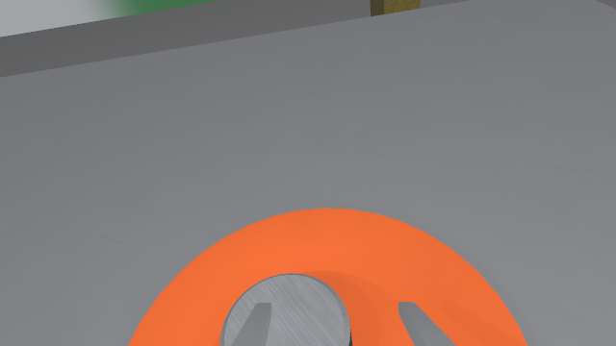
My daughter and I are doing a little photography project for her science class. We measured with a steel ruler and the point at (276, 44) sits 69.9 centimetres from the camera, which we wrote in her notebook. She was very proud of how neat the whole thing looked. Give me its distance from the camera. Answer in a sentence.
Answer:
In camera coordinates, the point at (276, 44) has a depth of 69.9 centimetres.
